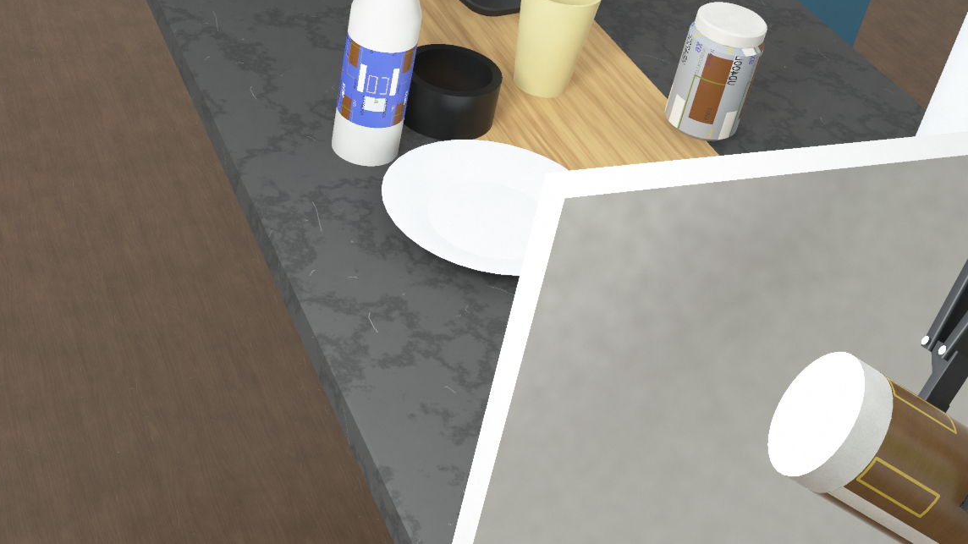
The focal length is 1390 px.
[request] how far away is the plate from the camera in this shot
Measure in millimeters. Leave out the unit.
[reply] 1194
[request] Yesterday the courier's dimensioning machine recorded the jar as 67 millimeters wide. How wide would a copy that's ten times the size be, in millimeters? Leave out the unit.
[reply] 670
